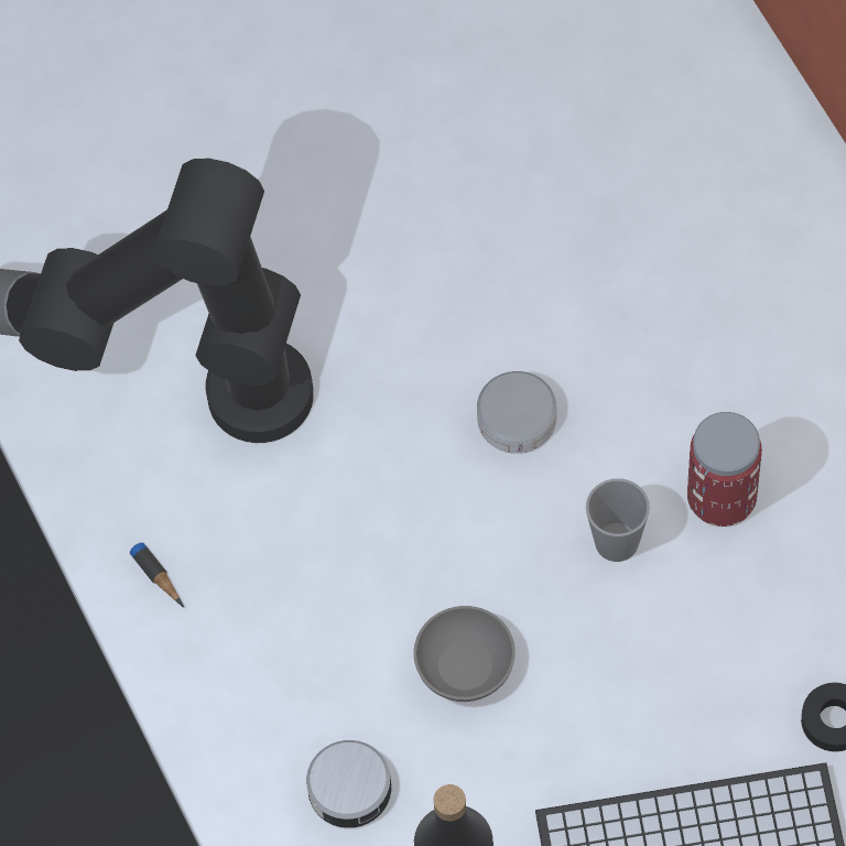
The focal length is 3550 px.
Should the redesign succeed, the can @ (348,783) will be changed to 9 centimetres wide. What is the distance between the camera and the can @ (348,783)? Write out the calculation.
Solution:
Actual size: about 8.5 cm
Endpoints: (306, 784), (390, 784)
Apparent size = 390 - 306 = 84 px
Distance from the camera = focal length * actual size / apparent size = 3550 * 8.5 / 84 = 359.2 cm
